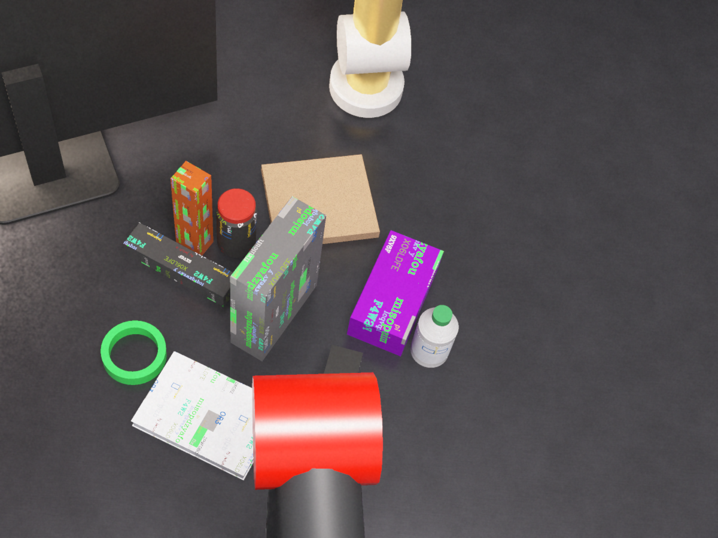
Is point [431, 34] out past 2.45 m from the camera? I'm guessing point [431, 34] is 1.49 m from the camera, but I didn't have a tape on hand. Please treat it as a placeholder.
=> no
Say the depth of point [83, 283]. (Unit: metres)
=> ~1.8 m
